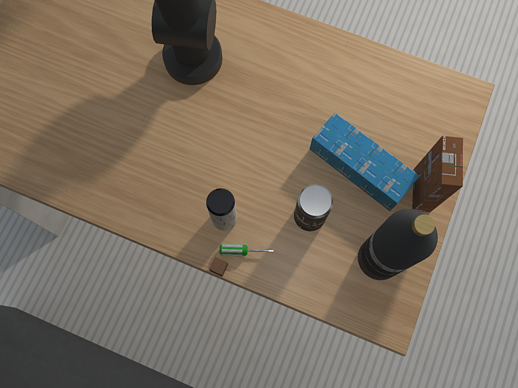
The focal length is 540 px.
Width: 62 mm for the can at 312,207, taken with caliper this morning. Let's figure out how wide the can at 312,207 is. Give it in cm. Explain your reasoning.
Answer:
Actual span = 6.2 cm (from the question)
There's nothing to calculate: the width is 6.2 cm.
